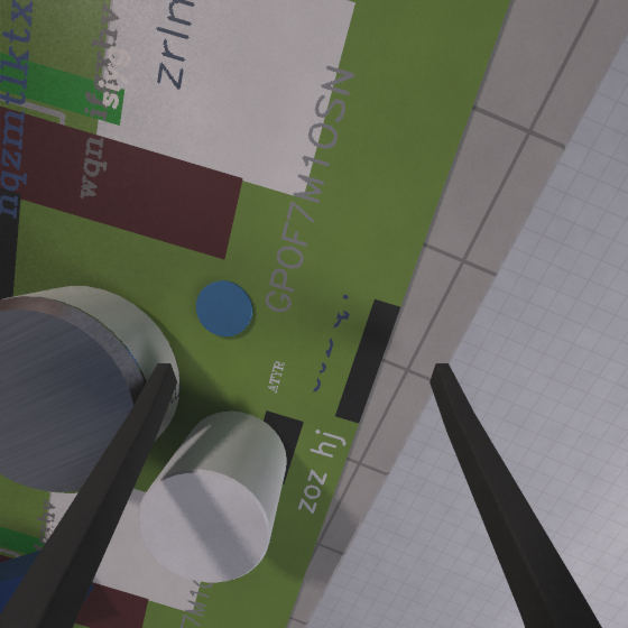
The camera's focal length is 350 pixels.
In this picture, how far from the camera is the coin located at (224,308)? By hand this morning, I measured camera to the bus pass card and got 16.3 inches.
About 6.2 inches.
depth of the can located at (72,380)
About 5.3 inches.
